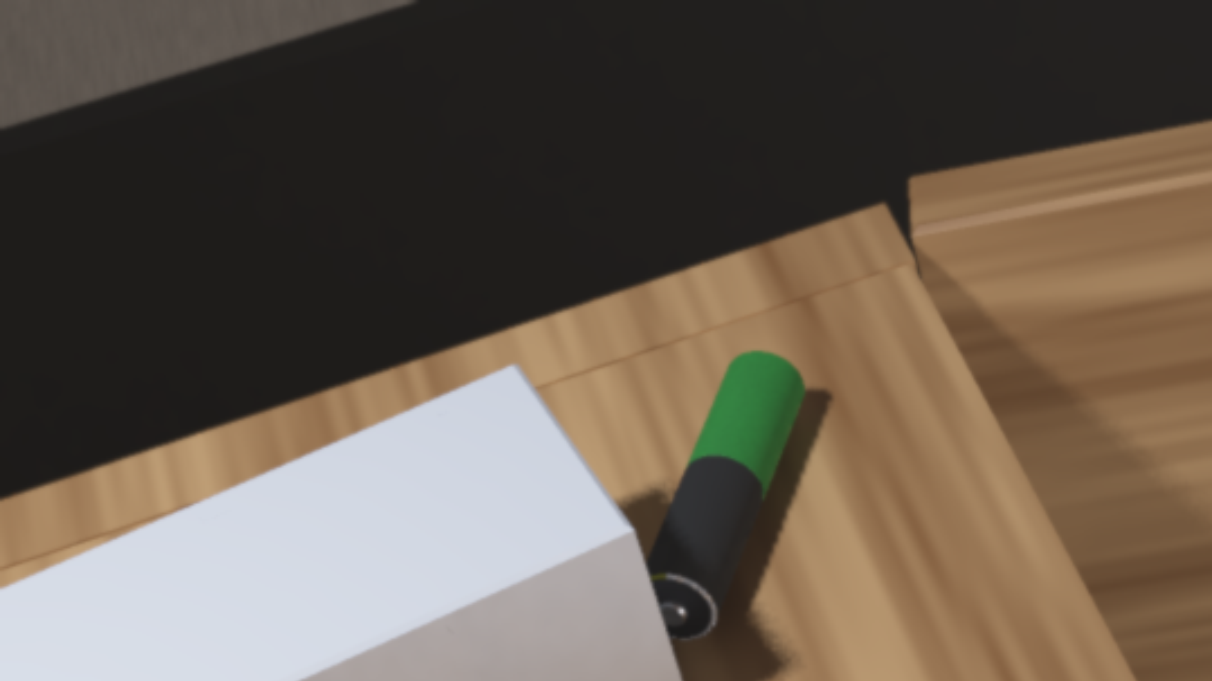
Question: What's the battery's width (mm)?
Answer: 10 millimeters

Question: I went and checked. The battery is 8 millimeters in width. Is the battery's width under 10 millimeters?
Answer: Yes

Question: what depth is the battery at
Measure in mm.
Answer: 359 millimeters

